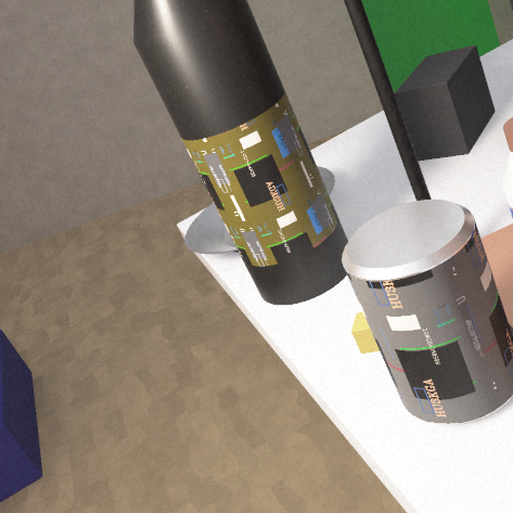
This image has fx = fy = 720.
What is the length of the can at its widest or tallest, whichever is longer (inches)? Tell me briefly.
Roughly 4.9 inches at its longest.
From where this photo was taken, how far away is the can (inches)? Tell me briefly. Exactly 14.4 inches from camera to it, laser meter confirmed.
Depth: 14.4 inches.
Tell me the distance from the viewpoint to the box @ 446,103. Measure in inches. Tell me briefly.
That's 26.9 inches.
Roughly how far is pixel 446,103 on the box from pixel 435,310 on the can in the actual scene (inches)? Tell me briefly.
It comes to 14.3 inches.
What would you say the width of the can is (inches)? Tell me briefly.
2.8 inches wide.
